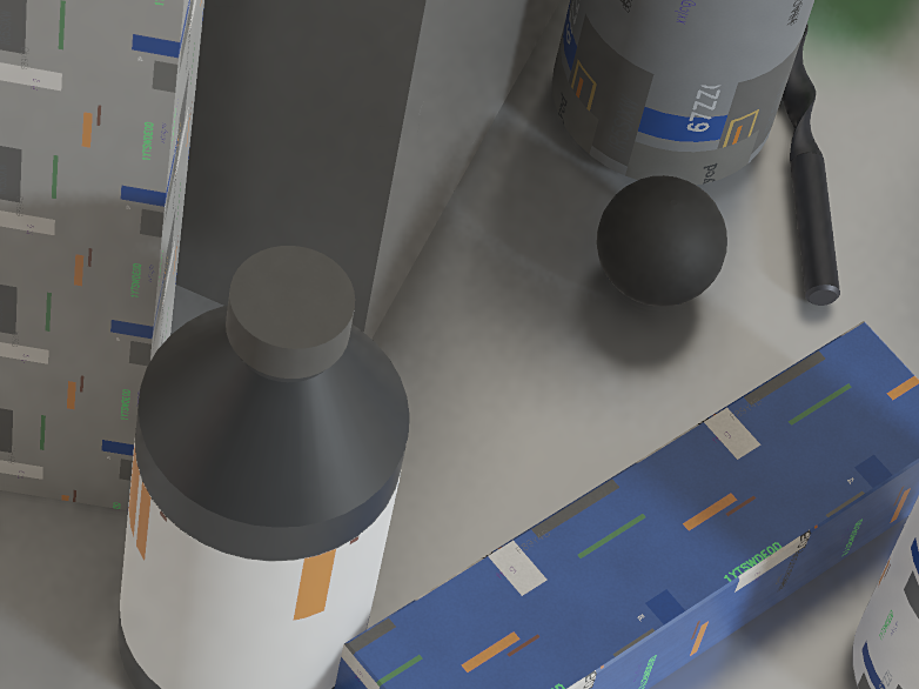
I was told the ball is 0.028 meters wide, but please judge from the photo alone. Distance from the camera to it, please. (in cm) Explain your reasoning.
Real size ≈ 3.9 cm
Edge pixels: (597, 241), (726, 241)
Apparent size = 726 - 597 = 129 px
Focal length ≈ 3350 px
Distance = focal length * real size / apparent size = 3350 * 3.9 / 129 = 101.3 cm
